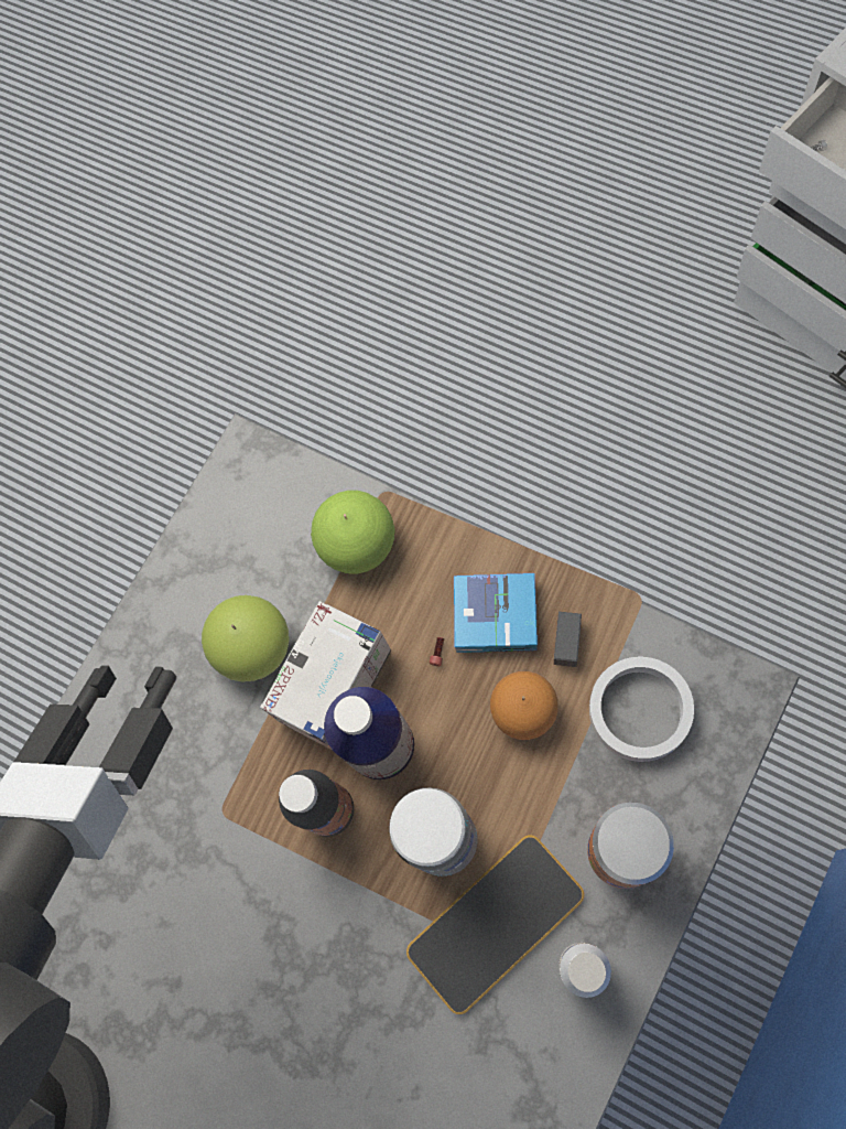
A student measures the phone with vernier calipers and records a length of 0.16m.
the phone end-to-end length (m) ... 0.16
